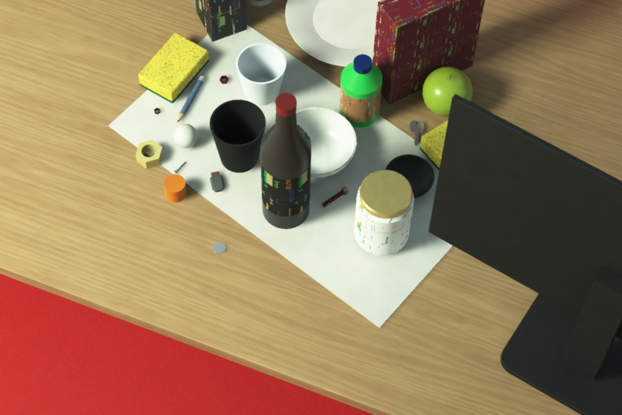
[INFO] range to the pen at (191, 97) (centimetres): 238
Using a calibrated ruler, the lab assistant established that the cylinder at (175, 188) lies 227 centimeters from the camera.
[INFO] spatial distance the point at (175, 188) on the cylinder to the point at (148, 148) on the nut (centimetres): 10
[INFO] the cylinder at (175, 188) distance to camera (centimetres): 227
